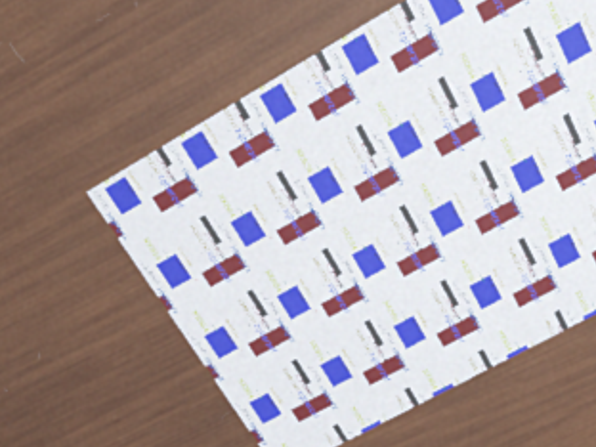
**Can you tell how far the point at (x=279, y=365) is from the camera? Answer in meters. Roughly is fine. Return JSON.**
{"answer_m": 0.42}

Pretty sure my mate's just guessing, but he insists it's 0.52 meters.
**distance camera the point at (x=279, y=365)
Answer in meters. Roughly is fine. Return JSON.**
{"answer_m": 0.42}

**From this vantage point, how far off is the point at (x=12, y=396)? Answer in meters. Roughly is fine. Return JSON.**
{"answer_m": 0.43}

